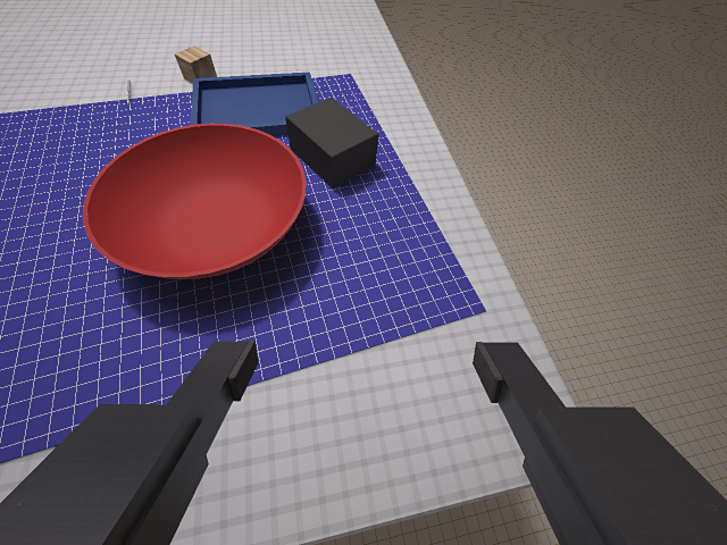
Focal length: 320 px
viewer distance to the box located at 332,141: 30 cm
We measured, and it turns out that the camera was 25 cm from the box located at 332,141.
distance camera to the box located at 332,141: 25 cm
